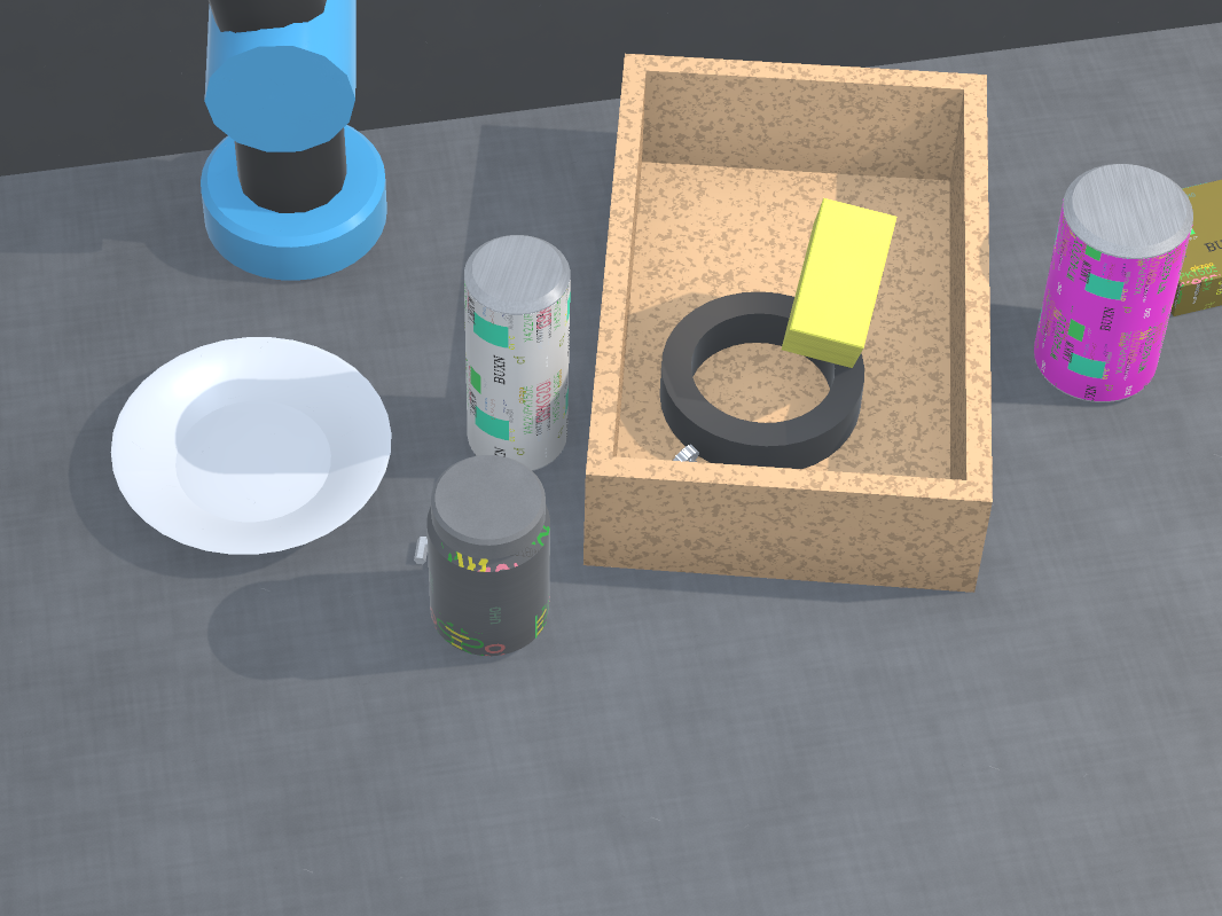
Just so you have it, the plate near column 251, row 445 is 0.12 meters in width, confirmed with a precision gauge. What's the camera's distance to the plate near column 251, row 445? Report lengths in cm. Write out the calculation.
Real size = 12.0 cm (as stated)
Opposite edges: (111, 445), (390, 445)
Apparent size = 390 - 111 = 279 px
Focal length ≈ 3030 px
Distance from the camera = focal length * real size / apparent size = 3030 * 12.0 / 279 = 130.3 cm
